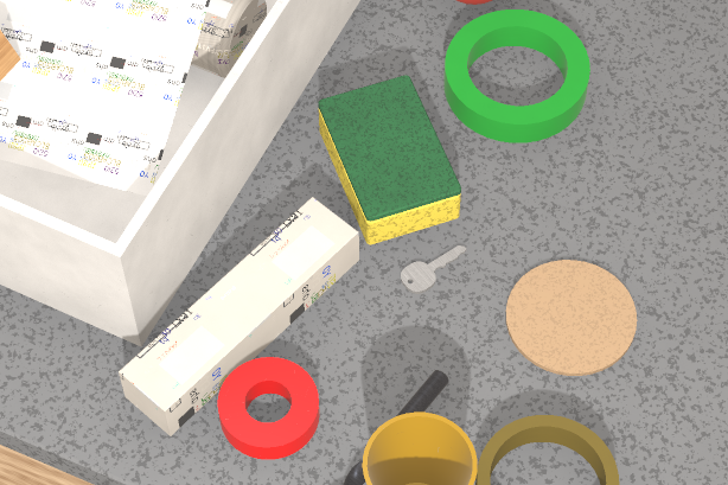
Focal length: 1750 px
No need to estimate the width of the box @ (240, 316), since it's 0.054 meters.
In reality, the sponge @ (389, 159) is 0.078 meters wide.
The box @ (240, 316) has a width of 0.054 meters.
